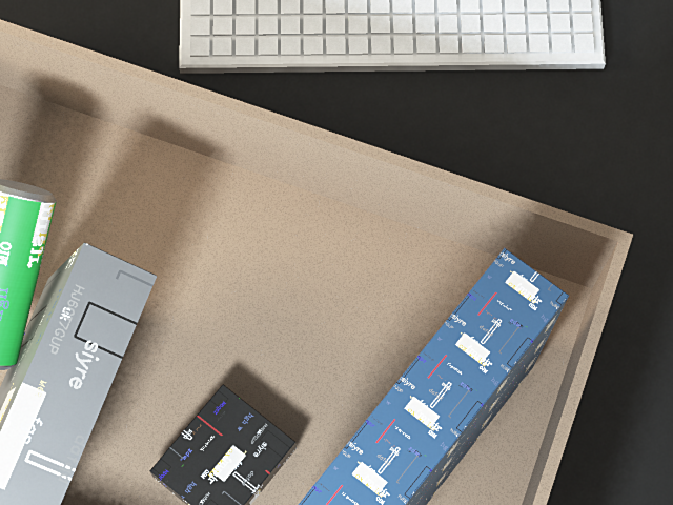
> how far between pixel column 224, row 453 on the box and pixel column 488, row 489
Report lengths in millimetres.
It comes to 206 mm.
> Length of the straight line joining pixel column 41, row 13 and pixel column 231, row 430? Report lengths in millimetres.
Straight line: 409 mm.
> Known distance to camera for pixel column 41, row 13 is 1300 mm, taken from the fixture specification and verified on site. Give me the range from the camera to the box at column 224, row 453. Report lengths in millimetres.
Depth: 1153 mm.
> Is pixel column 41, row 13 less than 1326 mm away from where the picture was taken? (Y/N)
Y
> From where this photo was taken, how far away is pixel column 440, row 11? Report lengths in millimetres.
The camera is 1285 mm from pixel column 440, row 11.
